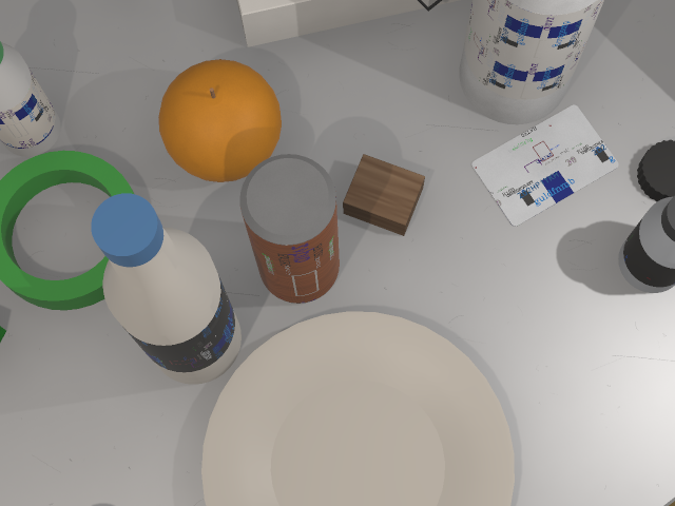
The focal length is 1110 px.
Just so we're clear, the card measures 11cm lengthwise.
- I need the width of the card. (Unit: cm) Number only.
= 7
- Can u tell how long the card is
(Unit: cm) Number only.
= 11
